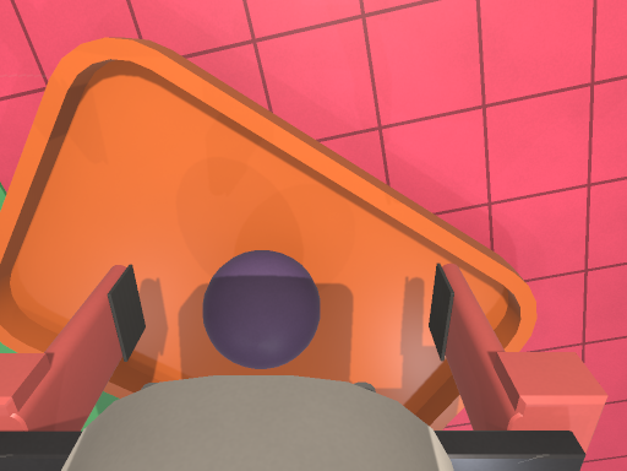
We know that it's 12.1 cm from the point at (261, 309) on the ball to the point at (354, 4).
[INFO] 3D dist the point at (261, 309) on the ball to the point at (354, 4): 12.1 cm
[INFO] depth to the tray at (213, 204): 20 cm
